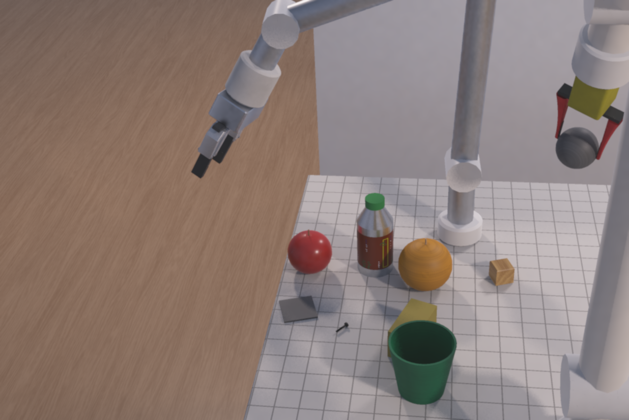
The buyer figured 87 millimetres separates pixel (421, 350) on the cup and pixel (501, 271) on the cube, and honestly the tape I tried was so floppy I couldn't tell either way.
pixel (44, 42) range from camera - 4456 millimetres
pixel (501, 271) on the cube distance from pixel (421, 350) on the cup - 229 millimetres
